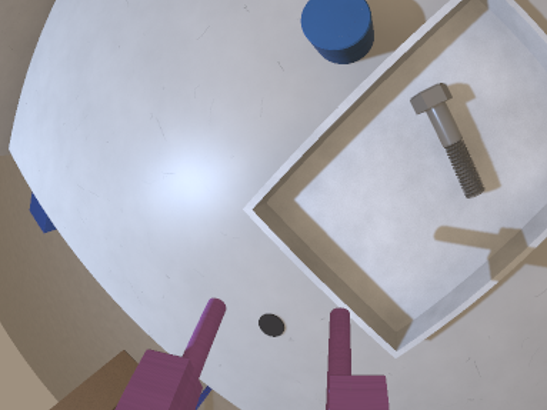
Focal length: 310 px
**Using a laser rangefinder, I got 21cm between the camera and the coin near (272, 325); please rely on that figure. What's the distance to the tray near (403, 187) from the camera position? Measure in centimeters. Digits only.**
16.1

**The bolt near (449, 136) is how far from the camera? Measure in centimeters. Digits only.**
13.3

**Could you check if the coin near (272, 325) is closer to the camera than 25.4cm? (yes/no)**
Yes

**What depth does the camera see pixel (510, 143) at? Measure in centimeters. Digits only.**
13.3

